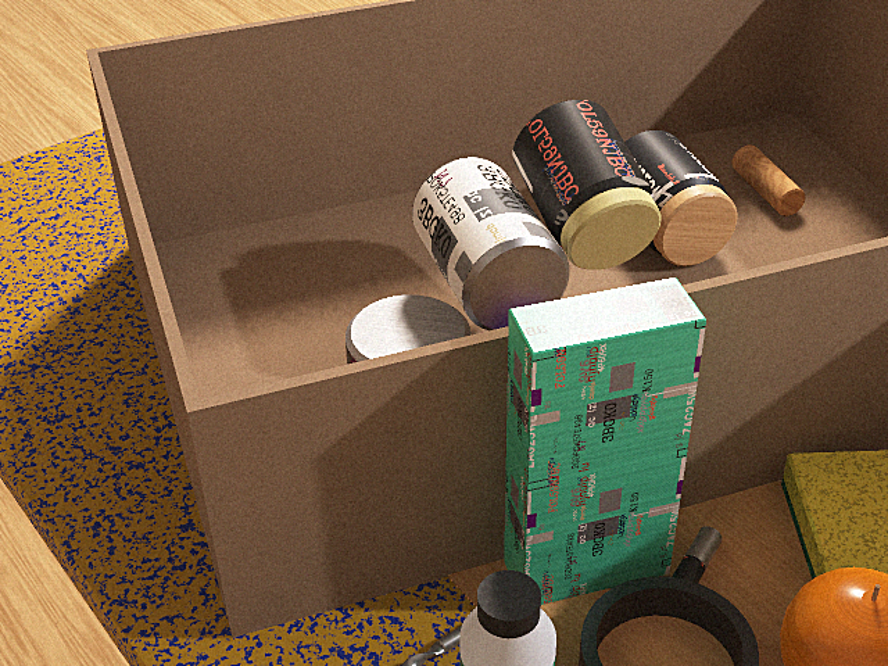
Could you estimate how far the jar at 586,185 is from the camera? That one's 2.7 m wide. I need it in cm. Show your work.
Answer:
2.7 m can't be right, so I'll go by the picture.
Actual size ≈ 6.9 cm
Endpoints: (538, 210), (634, 158)
Apparent size = √((634 - 538)² + (210 - 158)²) = 109 px
Focal length ≈ 1250 px
Distance from the camera = focal length · actual size / apparent size = 1250 · 6.9 / 109 = 79.1 cm
